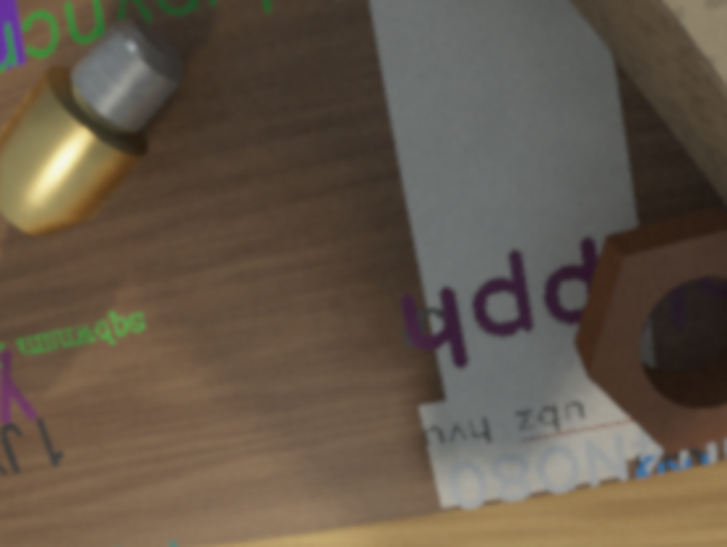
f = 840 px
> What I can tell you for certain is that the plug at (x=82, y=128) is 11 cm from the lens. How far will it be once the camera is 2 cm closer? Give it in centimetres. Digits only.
9
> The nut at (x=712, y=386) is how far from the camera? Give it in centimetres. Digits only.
11.8
